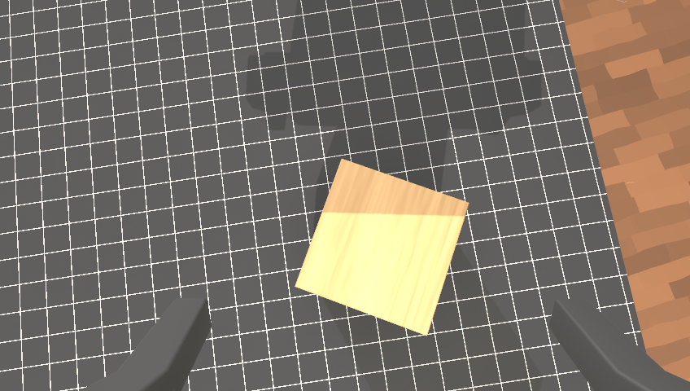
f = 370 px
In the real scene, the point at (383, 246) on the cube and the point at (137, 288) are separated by 126 mm, point to point.
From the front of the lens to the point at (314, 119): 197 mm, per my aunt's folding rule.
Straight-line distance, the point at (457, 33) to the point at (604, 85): 83 mm.
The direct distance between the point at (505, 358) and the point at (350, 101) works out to 150 mm.
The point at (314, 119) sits 197 mm from the camera.
